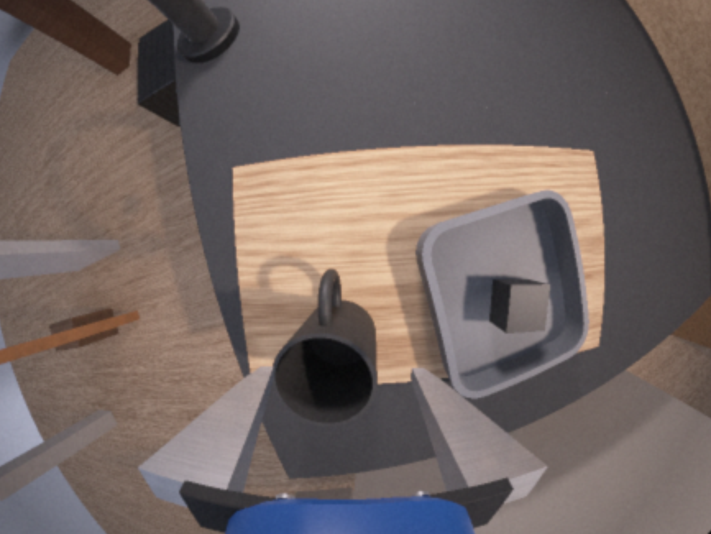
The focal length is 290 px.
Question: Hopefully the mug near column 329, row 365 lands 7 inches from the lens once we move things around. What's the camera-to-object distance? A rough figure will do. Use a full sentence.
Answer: Seen from the camera, the mug near column 329, row 365 lies at a depth of 11 inches.

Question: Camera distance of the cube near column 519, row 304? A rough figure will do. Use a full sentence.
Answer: The cube near column 519, row 304 has a depth from the camera of 9 inches.

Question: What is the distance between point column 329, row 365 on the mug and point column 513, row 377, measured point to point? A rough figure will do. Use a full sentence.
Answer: As the crow flies, point column 329, row 365 on the mug to point column 513, row 377 is 7 inches.

